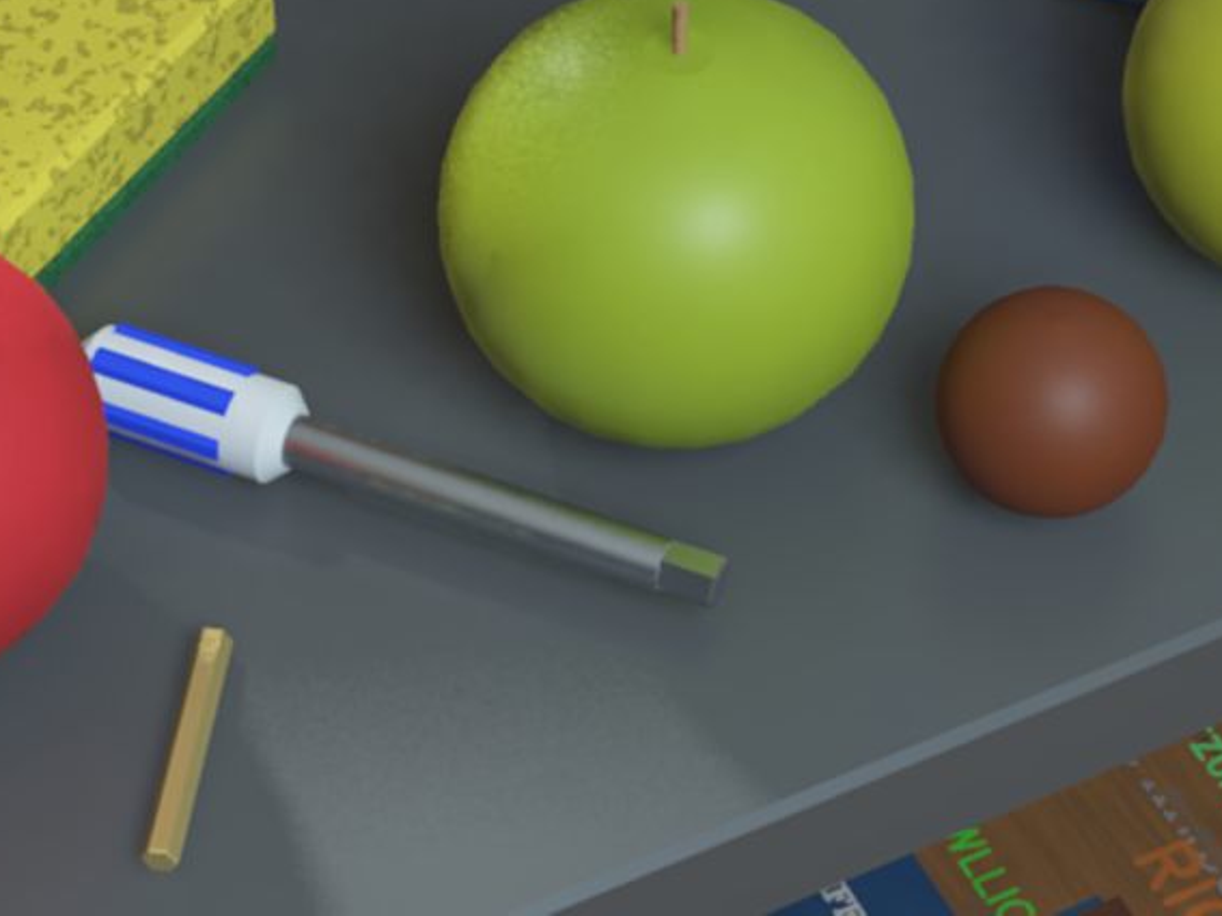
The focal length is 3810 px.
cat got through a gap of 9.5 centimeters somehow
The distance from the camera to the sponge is 70 centimeters.
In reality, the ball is 4 centimeters wide.
